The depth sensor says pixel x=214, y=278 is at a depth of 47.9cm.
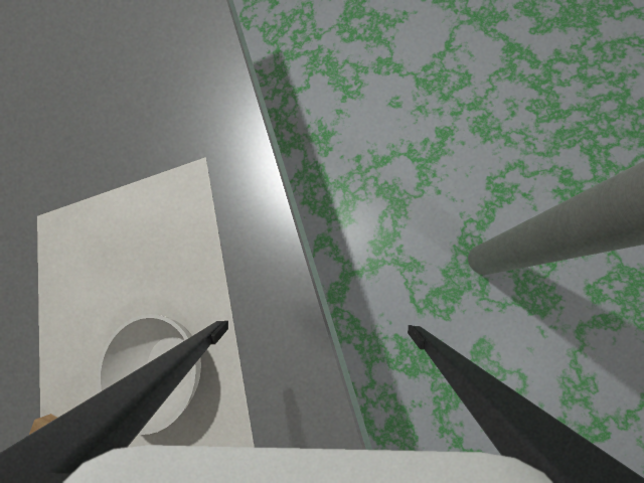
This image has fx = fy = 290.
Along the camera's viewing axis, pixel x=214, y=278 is 47.9cm out.
